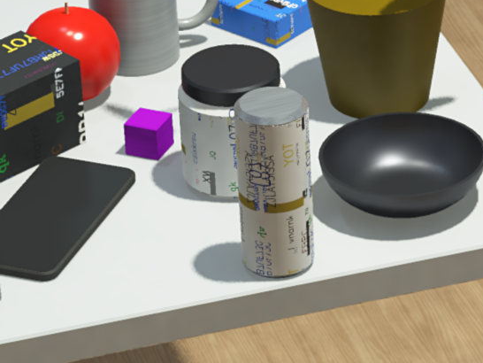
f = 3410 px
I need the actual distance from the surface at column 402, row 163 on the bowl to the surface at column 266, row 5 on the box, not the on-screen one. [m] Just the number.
0.25
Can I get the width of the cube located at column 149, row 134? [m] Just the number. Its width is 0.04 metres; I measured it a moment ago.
0.04
